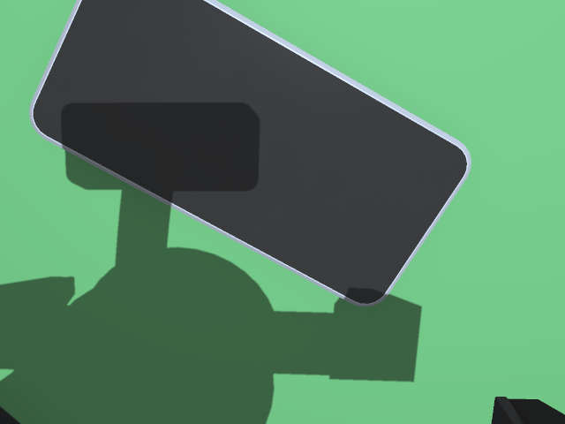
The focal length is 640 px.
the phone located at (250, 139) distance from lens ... 0.22 meters.
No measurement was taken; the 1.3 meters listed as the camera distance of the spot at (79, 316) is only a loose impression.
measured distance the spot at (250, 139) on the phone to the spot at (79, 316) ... 0.1 meters.
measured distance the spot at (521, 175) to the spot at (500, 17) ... 0.06 meters.
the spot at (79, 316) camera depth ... 0.25 meters.
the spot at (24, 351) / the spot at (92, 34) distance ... 0.13 meters.
